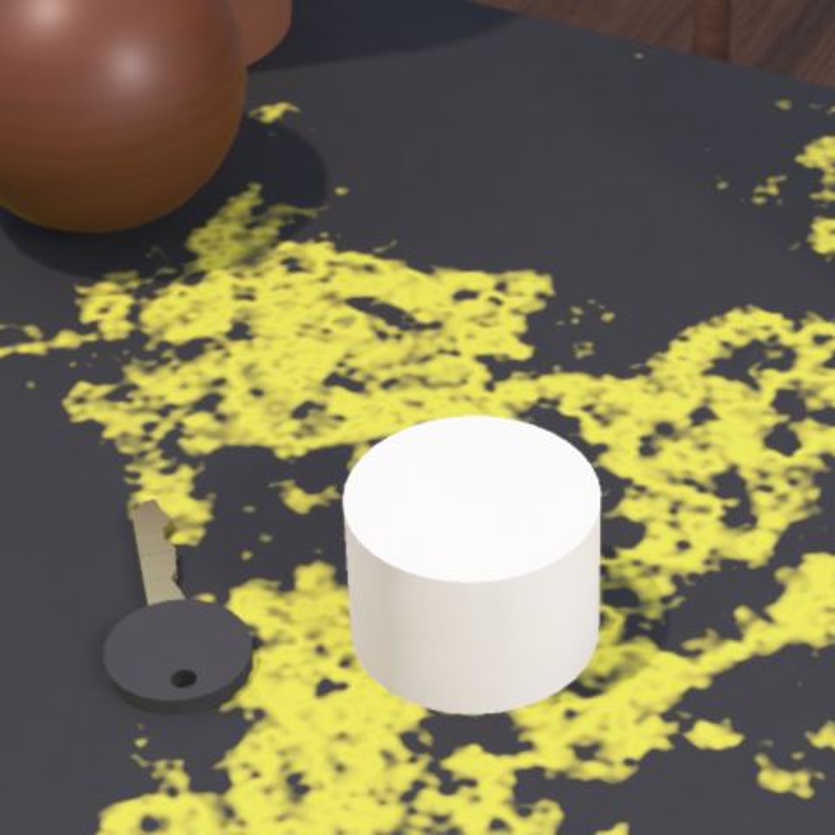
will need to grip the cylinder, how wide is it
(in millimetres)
I'd estimate 37 mm.
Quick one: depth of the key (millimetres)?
About 449 mm.
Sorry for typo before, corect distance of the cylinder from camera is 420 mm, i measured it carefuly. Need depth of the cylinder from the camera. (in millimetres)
That's 420 mm.
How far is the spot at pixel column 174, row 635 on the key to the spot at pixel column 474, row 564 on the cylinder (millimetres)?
It comes to 52 mm.
